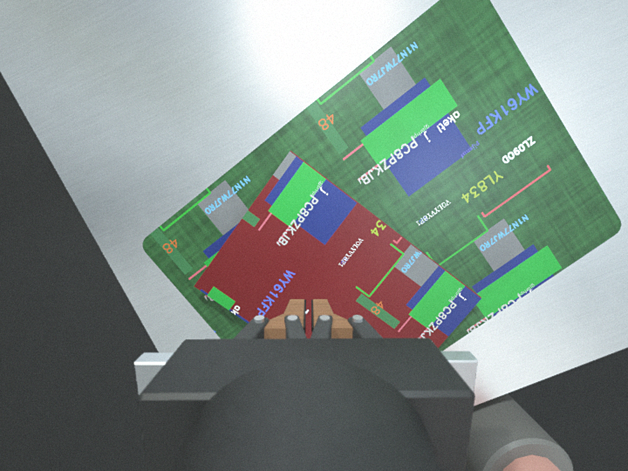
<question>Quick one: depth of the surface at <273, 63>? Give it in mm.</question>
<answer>That's 214 millimeters.</answer>
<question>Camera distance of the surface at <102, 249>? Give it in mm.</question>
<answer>About 236 millimeters.</answer>
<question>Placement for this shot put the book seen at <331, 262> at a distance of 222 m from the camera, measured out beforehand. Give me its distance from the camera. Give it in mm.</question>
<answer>That 222 m doesn't fit this picture. I'd estimate 222 millimeters.</answer>
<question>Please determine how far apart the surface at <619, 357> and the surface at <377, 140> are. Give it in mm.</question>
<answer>Straight line: 1809 millimeters.</answer>
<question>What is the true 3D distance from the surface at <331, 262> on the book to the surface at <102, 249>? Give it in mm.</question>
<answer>They're about 210 millimeters apart.</answer>
